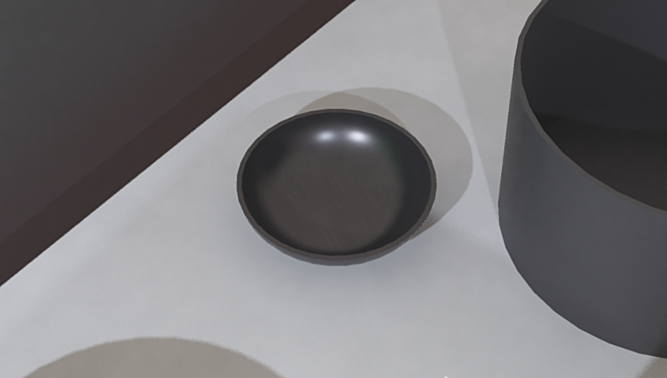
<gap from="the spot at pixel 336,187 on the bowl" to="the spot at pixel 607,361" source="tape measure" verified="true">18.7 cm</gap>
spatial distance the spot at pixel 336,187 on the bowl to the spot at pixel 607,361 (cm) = 18.7
